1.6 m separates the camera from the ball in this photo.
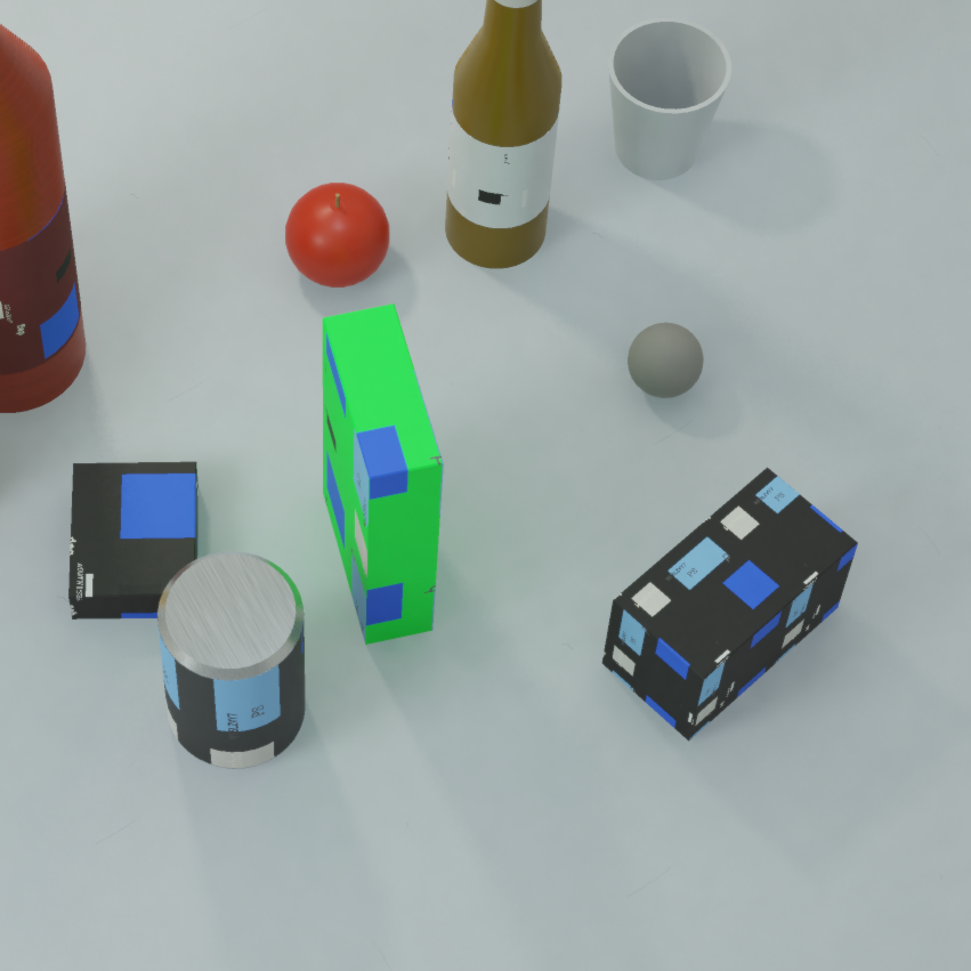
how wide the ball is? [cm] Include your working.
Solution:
Distance = 160.0 cm (from the question)
Edge pixels: (628, 360), (703, 360)
Apparent size = 703 − 628 = 75 px
Focal length ≈ 2870 px
Actual size = distance × apparent size / focal length = 160.0 × 75 / 2870 = 4.2 cm
